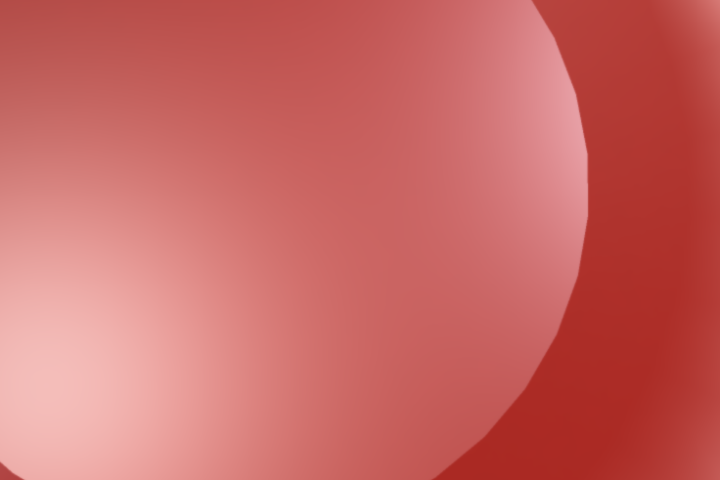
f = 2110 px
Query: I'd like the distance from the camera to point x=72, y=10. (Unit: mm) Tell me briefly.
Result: I'd say 376 millimeters.
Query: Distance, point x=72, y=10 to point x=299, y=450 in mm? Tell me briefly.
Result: approx 88 millimeters
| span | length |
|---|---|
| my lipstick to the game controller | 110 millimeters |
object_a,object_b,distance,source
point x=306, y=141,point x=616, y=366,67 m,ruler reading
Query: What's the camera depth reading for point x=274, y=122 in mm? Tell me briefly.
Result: 373 millimeters from the camera.
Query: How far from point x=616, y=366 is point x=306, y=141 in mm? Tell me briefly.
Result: I think there's been a mix-up: it looks like 67 millimeters, not 67 m.
